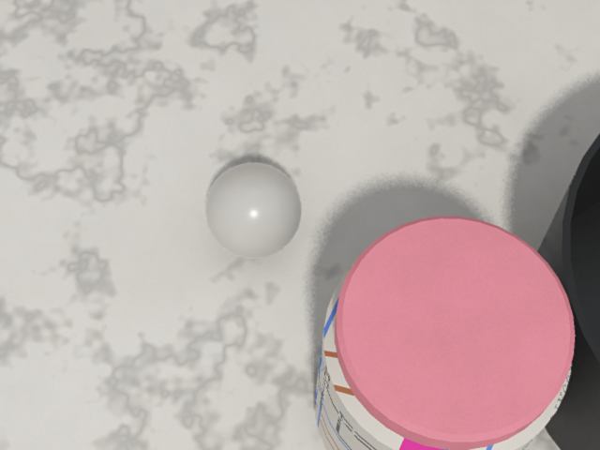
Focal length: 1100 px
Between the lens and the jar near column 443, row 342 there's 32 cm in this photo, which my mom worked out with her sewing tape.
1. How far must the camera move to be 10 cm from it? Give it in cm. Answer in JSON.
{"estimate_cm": 22}
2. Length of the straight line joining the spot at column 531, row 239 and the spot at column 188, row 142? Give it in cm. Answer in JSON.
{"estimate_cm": 14.5}
